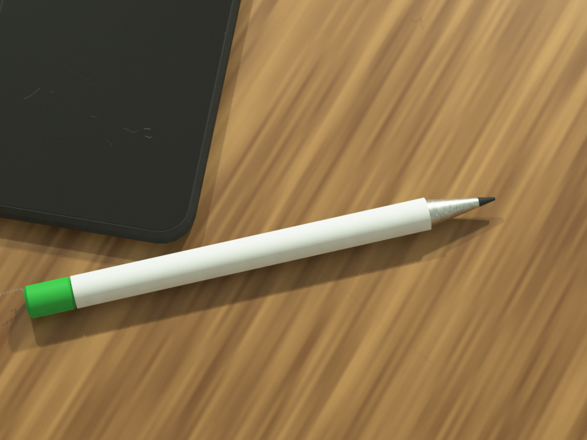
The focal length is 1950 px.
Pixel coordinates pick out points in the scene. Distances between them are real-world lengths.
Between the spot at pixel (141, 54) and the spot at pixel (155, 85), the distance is 1.2cm.
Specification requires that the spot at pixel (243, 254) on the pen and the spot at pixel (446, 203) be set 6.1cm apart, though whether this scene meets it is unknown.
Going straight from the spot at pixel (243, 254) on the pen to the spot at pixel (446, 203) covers 6.5cm.
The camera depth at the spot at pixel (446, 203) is 59.9cm.
